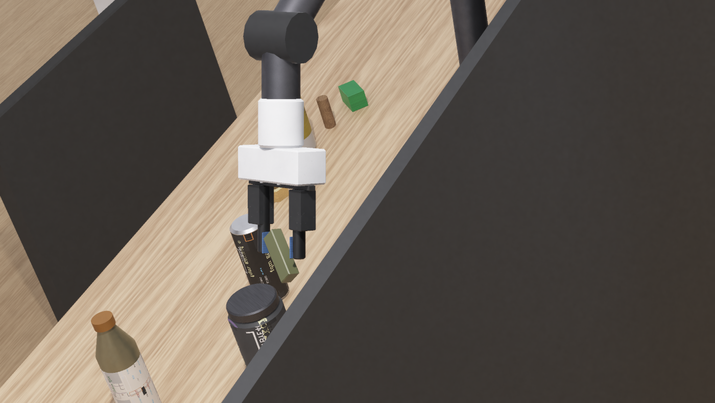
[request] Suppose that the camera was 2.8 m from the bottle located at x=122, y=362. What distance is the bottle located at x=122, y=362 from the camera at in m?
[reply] The camera is separated from the bottle located at x=122, y=362 by 2.8 m.
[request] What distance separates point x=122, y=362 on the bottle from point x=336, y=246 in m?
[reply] Point x=122, y=362 on the bottle and point x=336, y=246 are 0.9 m apart.
